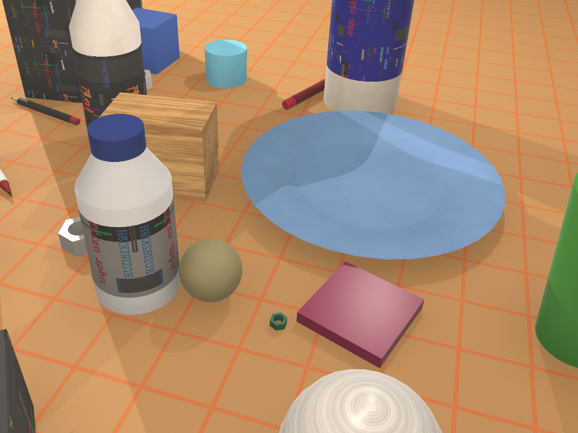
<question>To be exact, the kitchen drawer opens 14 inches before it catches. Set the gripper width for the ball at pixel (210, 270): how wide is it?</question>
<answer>roughly 1.5 inches</answer>
